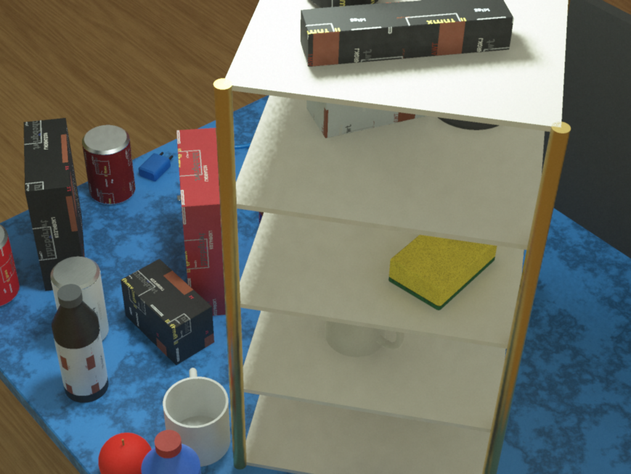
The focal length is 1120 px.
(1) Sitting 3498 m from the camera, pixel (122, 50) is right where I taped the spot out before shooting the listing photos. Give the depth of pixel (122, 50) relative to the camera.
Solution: That 3498 m doesn't fit this picture. I'd estimate 3498 millimeters.
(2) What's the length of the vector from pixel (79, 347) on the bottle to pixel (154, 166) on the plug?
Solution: 486 millimeters
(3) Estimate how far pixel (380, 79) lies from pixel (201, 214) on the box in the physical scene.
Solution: 505 millimeters
